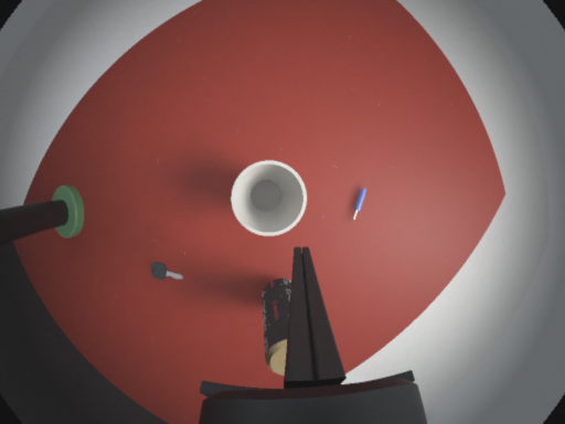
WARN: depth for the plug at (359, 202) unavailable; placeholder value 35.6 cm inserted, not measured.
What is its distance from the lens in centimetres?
27.1 cm, roughly.
